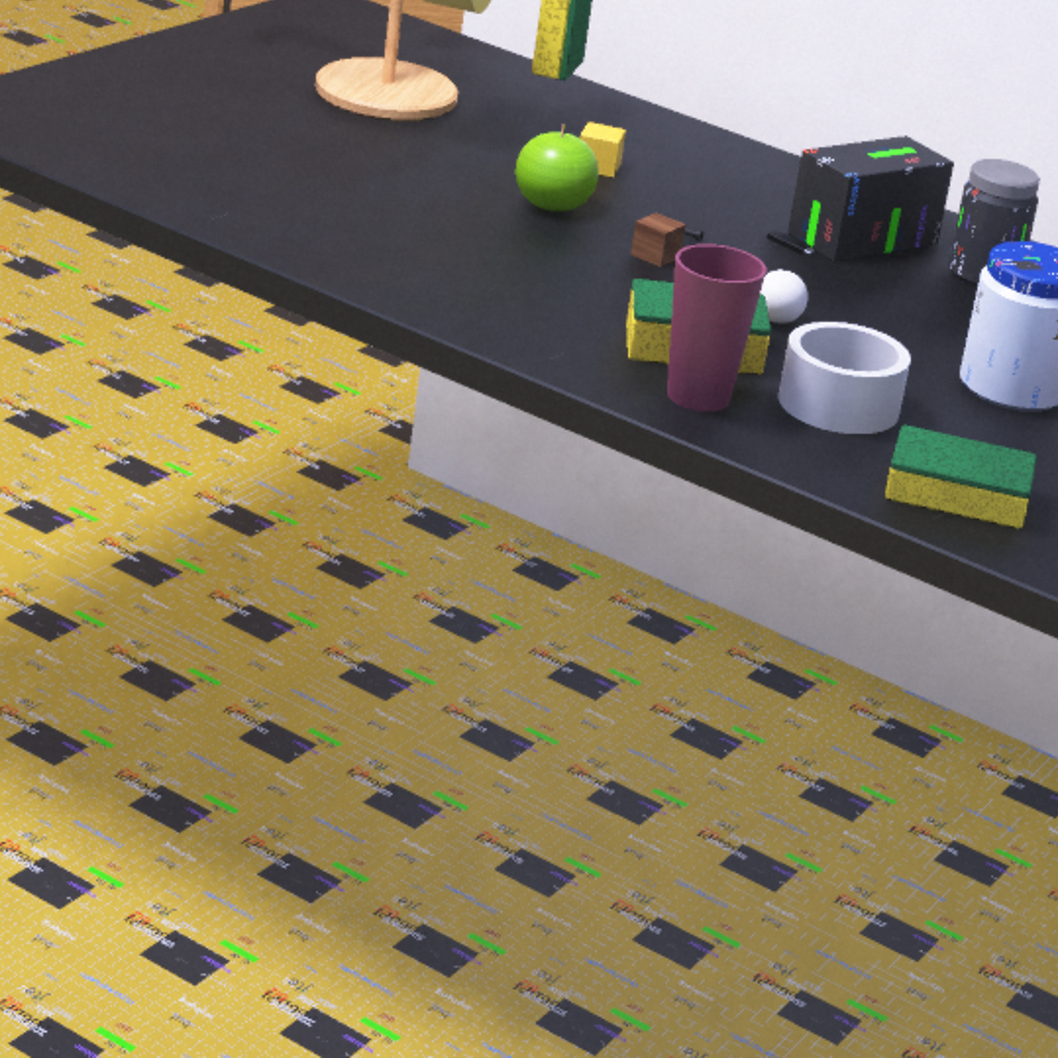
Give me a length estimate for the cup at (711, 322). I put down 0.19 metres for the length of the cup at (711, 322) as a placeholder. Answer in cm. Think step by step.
Depth ≈ 202.2 cm
Edges: (684, 407), (725, 245)
Apparent size = √((725 − 684)² + (407 − 245)²) = 167 px
Focal length ≈ 2720 px
Physical size = depth × apparent size / focal length = 202.2 × 167 / 2720 = 12.4 cm
